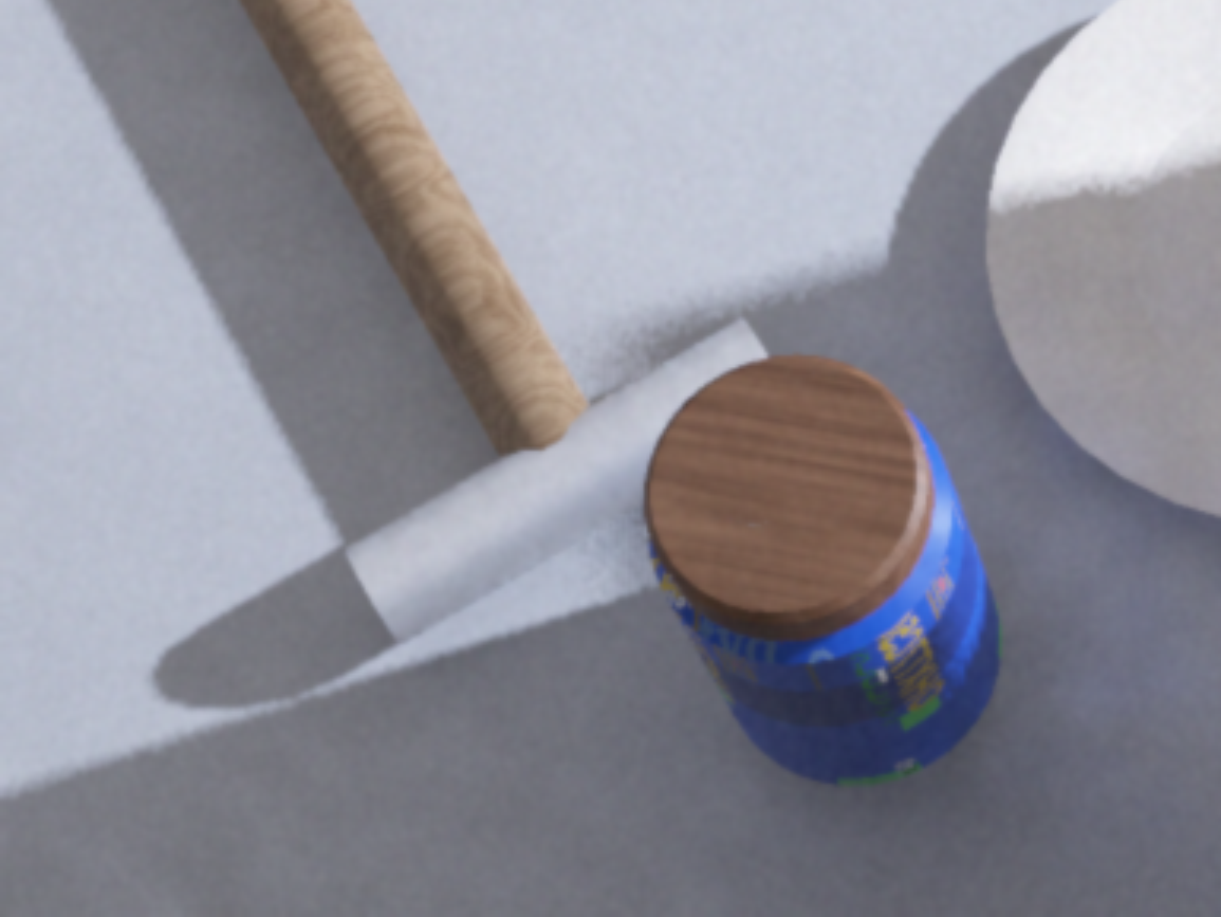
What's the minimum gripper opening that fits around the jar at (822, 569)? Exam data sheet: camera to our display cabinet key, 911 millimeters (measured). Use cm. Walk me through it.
Distance ≈ 93.9 cm
Endpoints: (683, 626), (962, 514)
Size in the image = √((962 - 683)² + (626 - 514)²) = 301 px
Focal length ≈ 4320 px
Real size = distance × size in the image / focal length = 93.9 × 301 / 4320 = 6.5 cm
